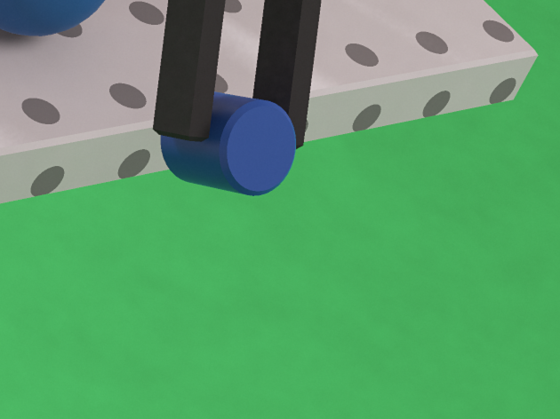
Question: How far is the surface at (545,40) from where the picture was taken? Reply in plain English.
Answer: The distance from the camera to the surface at (545,40) is 289.4 centimetres.

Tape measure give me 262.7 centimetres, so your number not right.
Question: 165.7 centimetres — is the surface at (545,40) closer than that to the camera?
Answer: No

